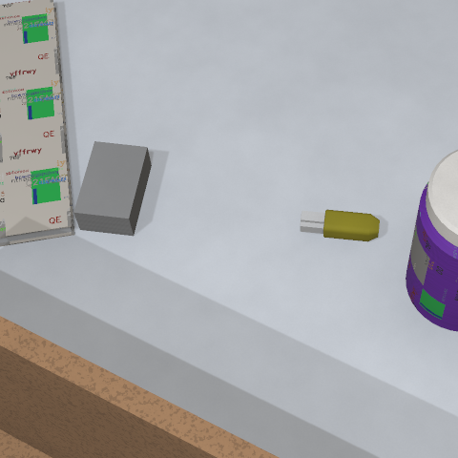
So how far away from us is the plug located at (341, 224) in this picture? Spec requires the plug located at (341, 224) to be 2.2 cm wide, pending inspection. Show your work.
Real size ≈ 1.7 cm
Opposite edges: (338, 237), (341, 211)
Apparent size = sqrt((341 - 338)^2 + (237 - 211)^2) = 26 px
Focal length ≈ 990 px
Depth = focal length * real size / apparent size = 990 * 1.7 / 26 = 64.7 cm
